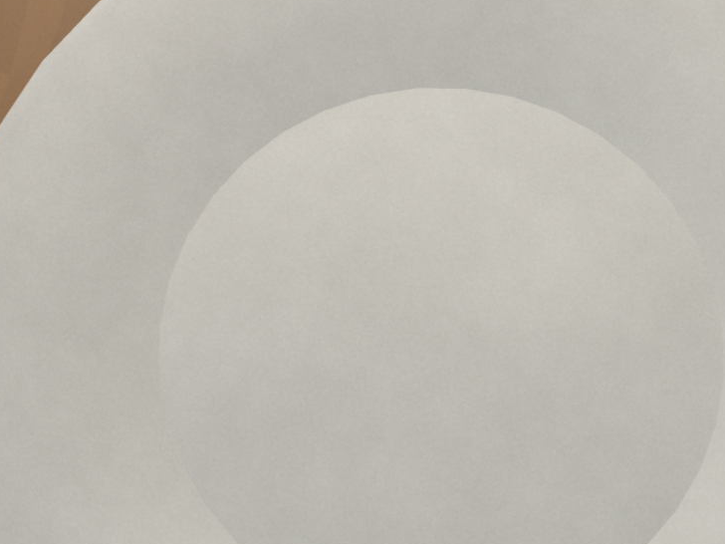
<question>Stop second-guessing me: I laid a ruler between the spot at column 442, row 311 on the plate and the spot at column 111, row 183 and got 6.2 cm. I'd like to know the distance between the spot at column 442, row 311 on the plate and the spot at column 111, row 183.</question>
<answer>6.2 cm</answer>
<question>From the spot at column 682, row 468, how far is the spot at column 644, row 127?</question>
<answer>About 6.2 cm</answer>
